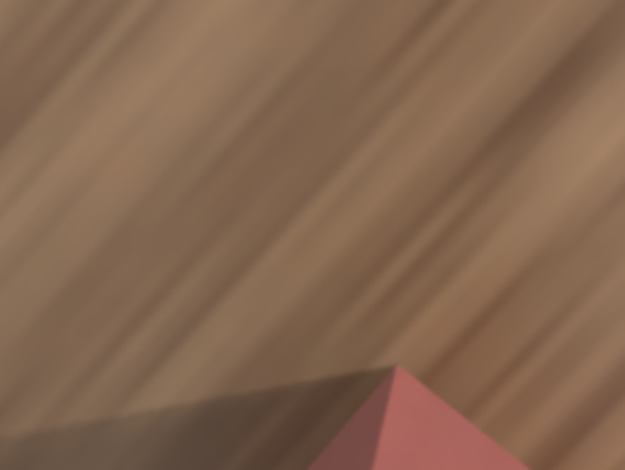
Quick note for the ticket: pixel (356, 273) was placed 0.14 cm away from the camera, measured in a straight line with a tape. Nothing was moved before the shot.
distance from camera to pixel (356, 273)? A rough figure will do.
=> It looks closer to 0.14 metres, so I'd double-check that 0.14 cm.
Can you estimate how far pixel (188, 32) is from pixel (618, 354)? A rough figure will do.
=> 0.06 metres
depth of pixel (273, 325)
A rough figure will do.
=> 0.14 metres
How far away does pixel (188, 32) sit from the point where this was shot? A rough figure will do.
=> 0.14 metres
